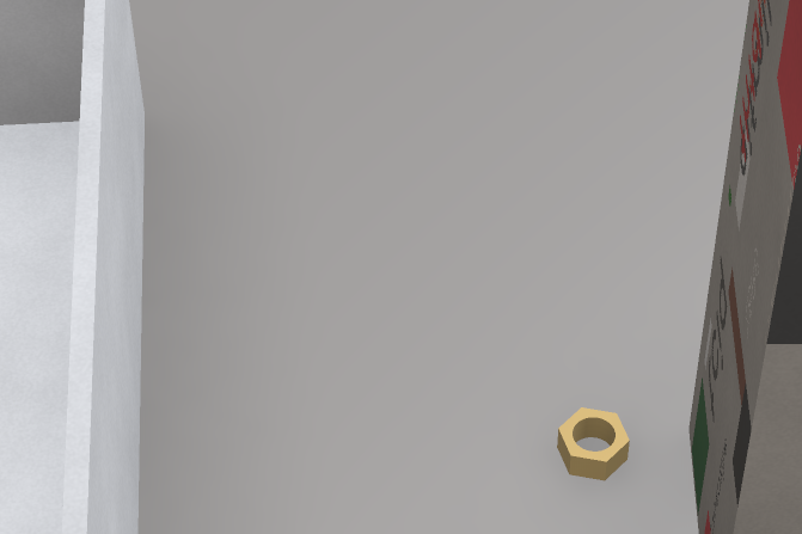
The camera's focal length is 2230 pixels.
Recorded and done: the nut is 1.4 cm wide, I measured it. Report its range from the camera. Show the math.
Real size = 1.4 cm (as stated)
Opposite edges: (558, 438), (627, 449)
Size in the image = √((627 - 558)² + (449 - 438)²) = 70 px
Distance from the camera = focal length · real size / size in the image = 2230 · 1.4 / 70 = 44.6 cm
